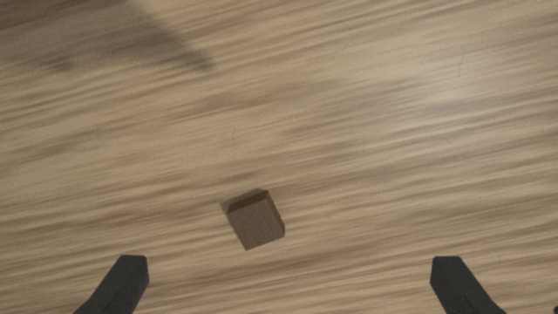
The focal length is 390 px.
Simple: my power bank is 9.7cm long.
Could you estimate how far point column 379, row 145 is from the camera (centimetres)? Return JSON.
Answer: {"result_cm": 27.8}
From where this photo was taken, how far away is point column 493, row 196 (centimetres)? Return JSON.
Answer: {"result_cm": 28.7}
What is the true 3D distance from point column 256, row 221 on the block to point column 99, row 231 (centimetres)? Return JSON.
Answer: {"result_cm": 12.9}
